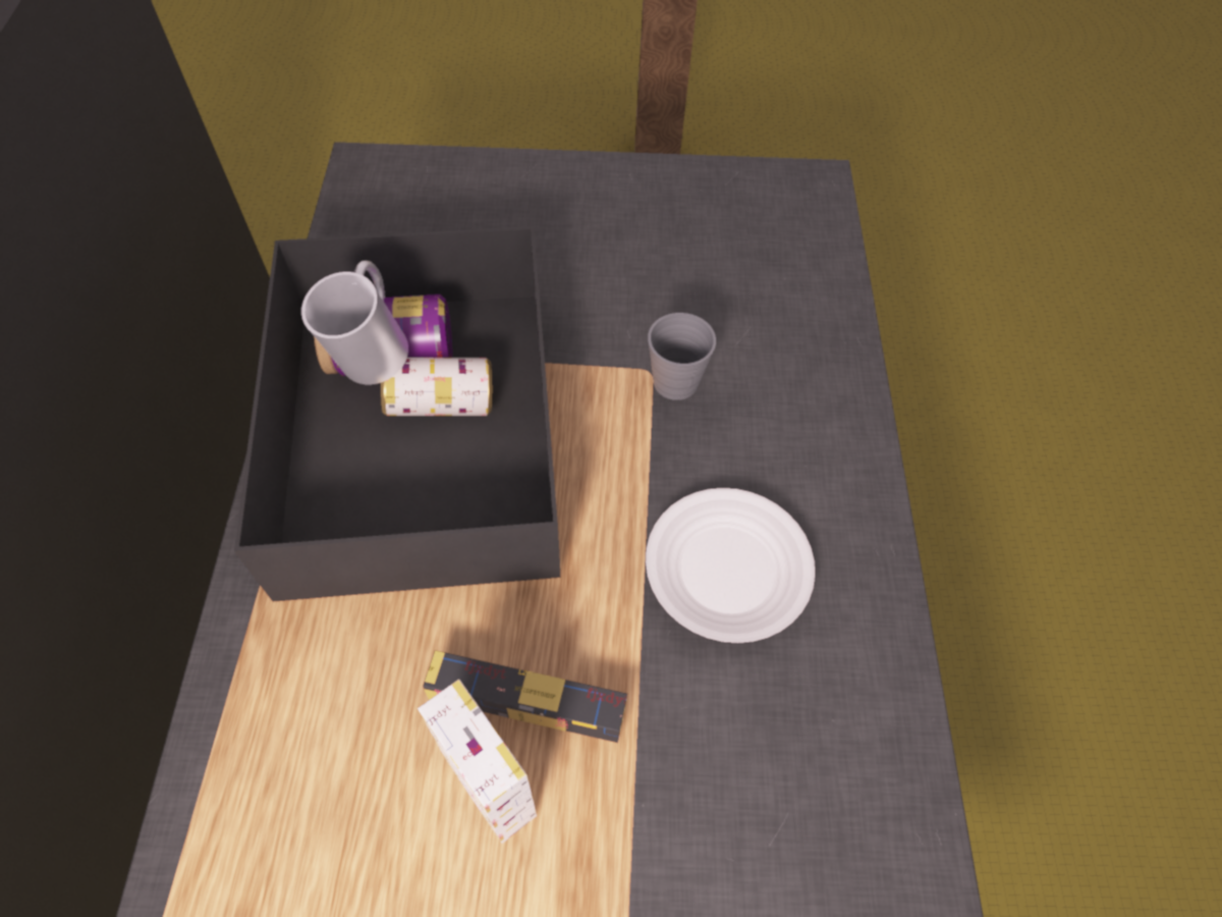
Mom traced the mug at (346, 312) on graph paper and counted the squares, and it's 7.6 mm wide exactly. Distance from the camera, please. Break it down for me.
7.6 mm can't be right, so I'll go by the picture.
Physical size ≈ 7.6 cm
Edge pixels: (321, 343), (390, 314)
Size in the image = sqrt((390 - 321)^2 + (343 - 314)^2) = 75 px
Focal length ≈ 890 px
Distance from the camera = focal length * physical size / size in the image = 890 * 7.6 / 75 = 90.2 cm
